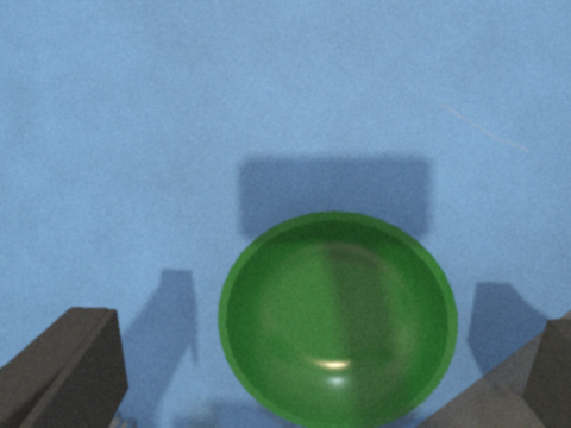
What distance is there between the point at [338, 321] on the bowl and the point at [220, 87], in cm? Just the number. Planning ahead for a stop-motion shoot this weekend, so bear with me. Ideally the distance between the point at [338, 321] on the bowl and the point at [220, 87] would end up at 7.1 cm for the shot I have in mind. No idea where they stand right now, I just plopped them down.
9.6
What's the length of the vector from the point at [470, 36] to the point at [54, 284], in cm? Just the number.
18.2
